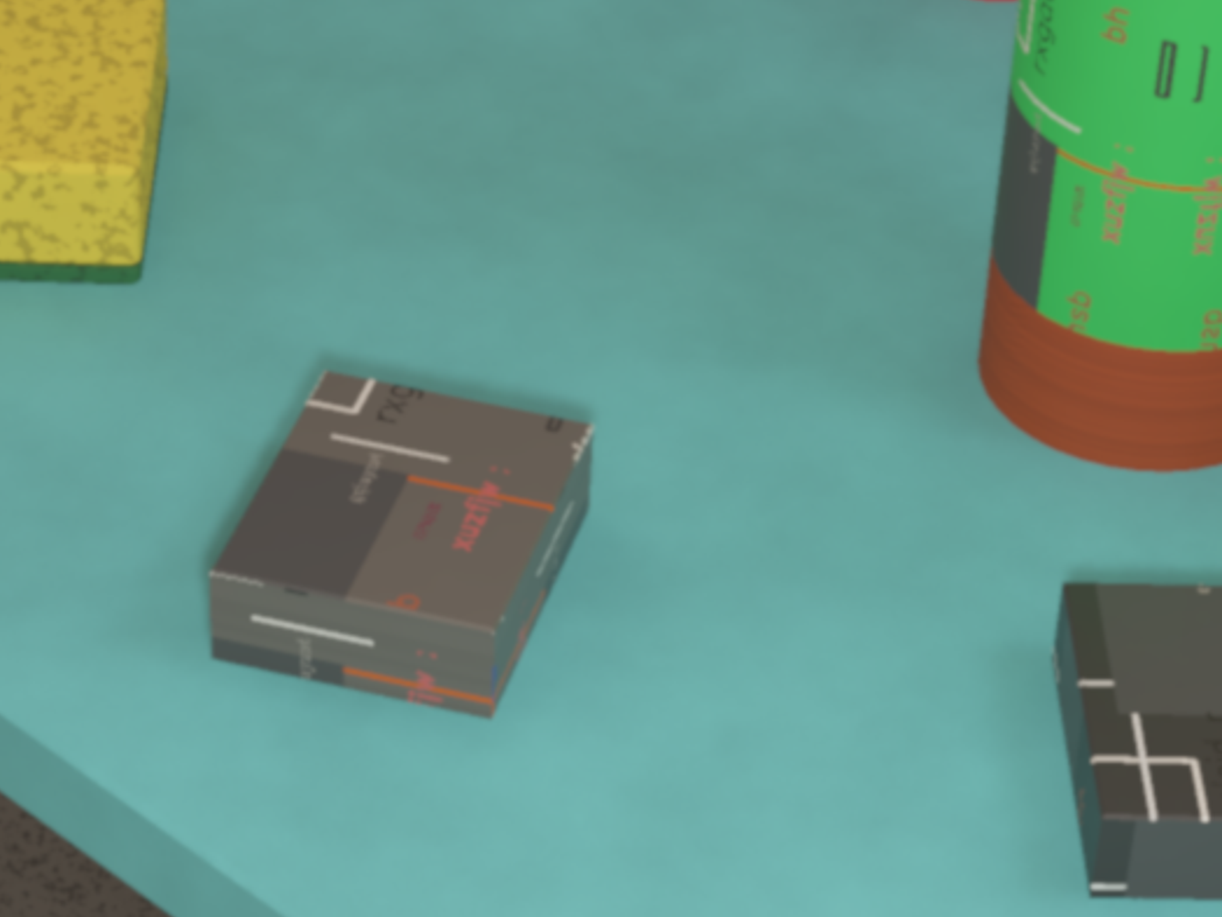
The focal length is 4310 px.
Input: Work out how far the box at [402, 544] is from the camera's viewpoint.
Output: about 1064 millimeters
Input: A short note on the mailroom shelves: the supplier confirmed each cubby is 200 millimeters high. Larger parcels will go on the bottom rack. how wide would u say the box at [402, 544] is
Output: about 81 millimeters
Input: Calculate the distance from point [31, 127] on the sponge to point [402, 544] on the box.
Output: about 199 millimeters
